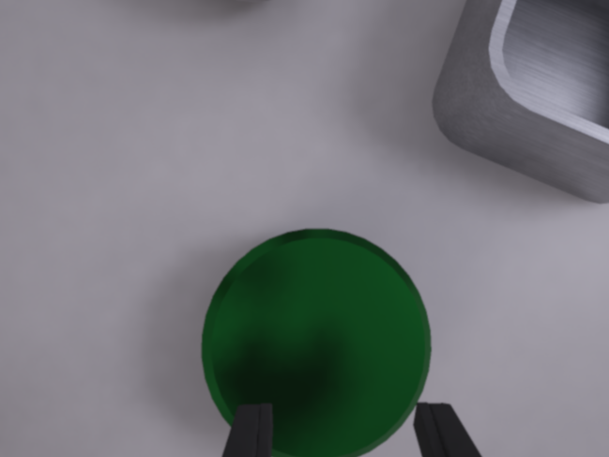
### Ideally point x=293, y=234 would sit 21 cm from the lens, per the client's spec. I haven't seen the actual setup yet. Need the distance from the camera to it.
roughly 16.2 cm

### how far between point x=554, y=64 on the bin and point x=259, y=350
roughly 19.3 cm

